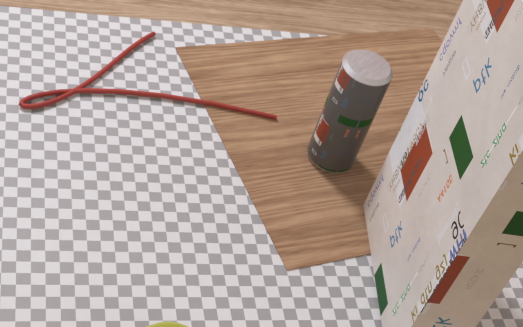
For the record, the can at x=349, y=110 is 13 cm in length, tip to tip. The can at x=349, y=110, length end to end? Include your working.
Real span ≈ 13.0 cm (from the question)
Answer: 13.0 cm
